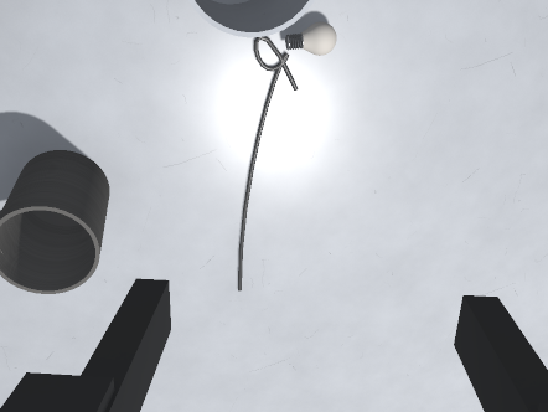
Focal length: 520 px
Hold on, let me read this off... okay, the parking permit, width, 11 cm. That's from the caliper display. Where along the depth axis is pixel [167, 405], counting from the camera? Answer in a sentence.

The camera sees pixel [167, 405] at a depth of 59.8 cm.

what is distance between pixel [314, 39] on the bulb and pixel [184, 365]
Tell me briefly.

Straight-line distance, pixel [314, 39] on the bulb to pixel [184, 365]: 37.1 cm.

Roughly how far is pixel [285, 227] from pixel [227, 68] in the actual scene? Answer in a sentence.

A string stretched from pixel [285, 227] to pixel [227, 68] would measure 16.5 cm.

